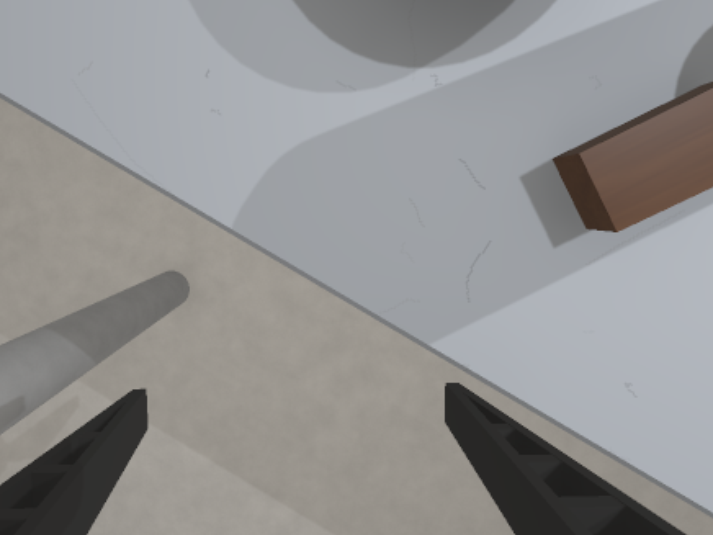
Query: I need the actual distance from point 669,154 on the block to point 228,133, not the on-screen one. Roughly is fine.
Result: 14 cm
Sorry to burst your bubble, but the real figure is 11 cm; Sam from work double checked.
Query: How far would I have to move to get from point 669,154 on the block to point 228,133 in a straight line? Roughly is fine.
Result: 11 cm
